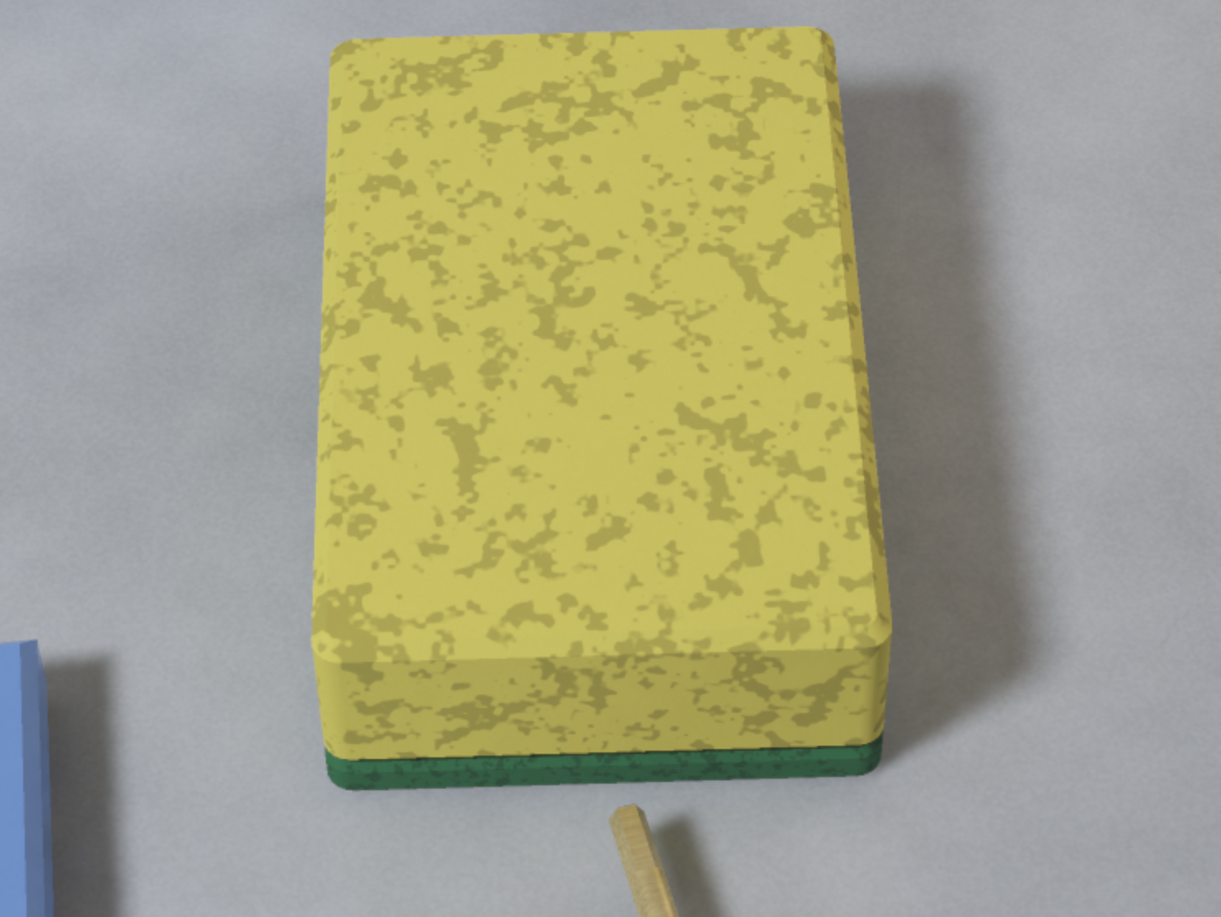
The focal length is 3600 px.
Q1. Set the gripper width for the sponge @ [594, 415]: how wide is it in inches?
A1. About 3 in

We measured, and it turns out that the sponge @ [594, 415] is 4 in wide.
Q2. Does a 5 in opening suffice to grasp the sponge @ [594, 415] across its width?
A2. Yes

